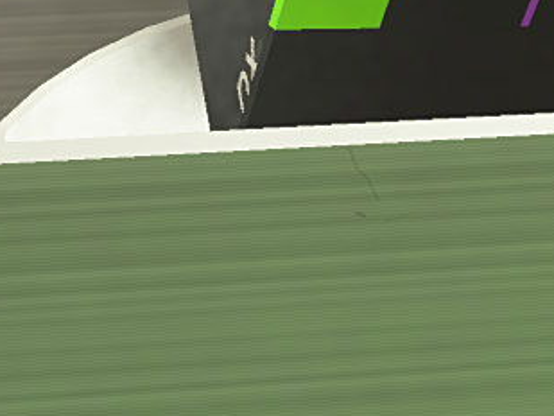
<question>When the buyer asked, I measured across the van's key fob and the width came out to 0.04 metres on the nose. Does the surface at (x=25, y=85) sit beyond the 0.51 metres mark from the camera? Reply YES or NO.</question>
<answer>YES</answer>
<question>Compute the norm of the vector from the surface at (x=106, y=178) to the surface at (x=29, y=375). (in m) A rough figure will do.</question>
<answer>0.02 metres</answer>
